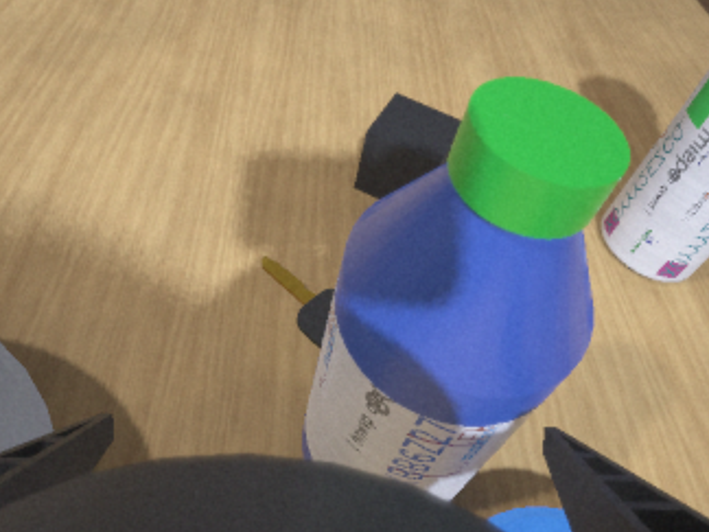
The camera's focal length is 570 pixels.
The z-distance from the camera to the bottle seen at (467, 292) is 4.2 in.
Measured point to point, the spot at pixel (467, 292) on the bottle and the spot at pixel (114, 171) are 8.5 in apart.
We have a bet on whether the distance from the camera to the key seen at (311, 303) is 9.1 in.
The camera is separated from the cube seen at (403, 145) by 10.1 in.
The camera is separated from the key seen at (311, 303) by 9.4 in.
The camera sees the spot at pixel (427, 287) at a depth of 4.3 in.
